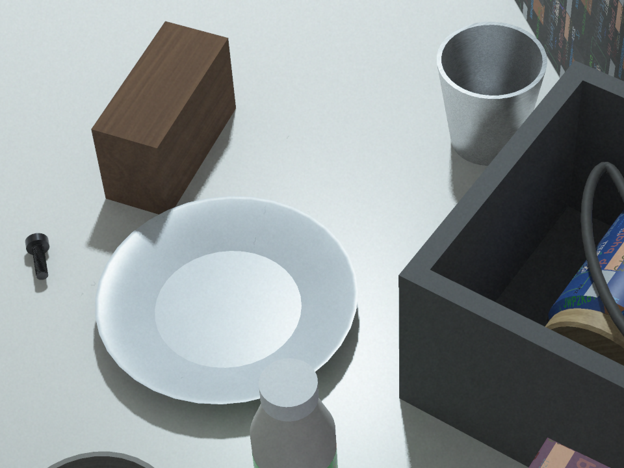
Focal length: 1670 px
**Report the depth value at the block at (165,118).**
approximately 1078mm

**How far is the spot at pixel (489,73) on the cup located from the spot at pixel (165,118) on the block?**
approximately 226mm

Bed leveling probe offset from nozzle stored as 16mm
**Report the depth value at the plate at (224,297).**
approximately 1063mm

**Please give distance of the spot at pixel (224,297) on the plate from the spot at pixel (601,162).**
approximately 254mm

